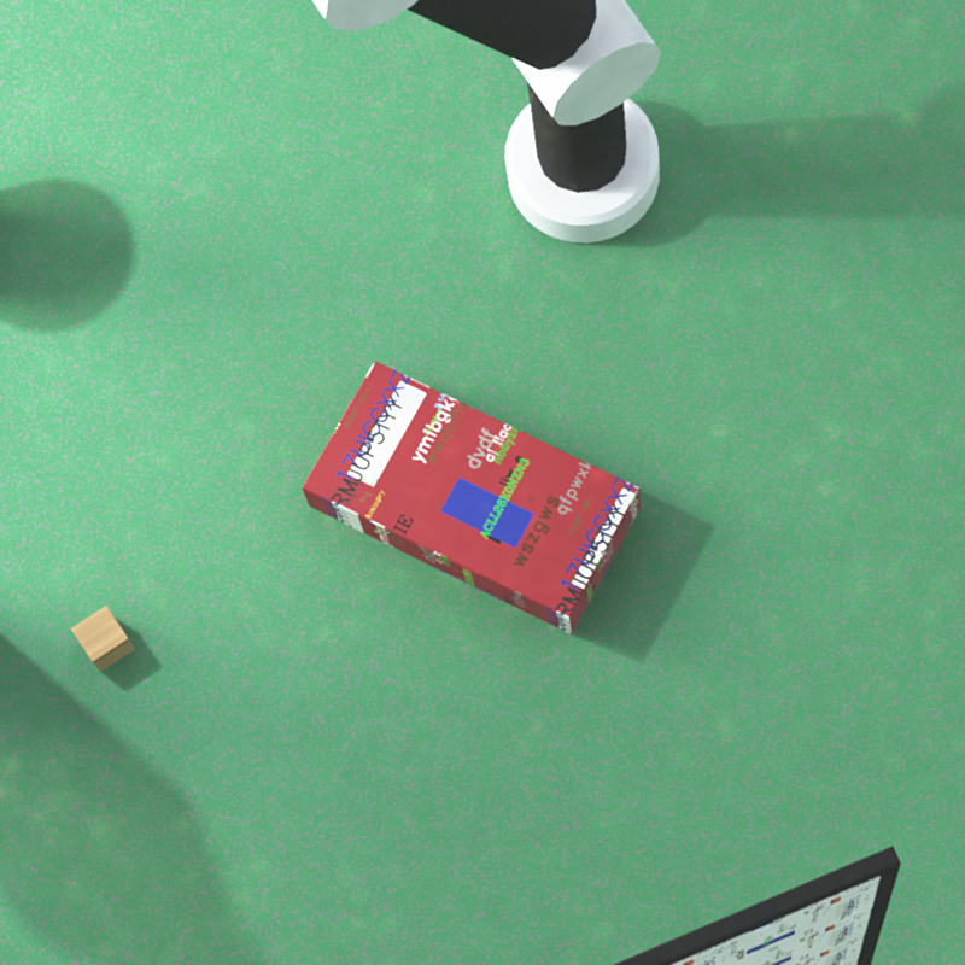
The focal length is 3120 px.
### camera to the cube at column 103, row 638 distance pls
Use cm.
The camera is 174 centimetres from the cube at column 103, row 638.

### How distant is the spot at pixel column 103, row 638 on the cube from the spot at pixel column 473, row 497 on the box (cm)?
Approximately 22 centimetres.

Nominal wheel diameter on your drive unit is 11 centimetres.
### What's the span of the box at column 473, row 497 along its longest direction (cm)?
It comes to about 17 centimetres.

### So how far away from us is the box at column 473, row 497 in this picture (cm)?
That's 175 centimetres.

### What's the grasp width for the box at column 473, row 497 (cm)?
I'd put it at 9 centimetres.

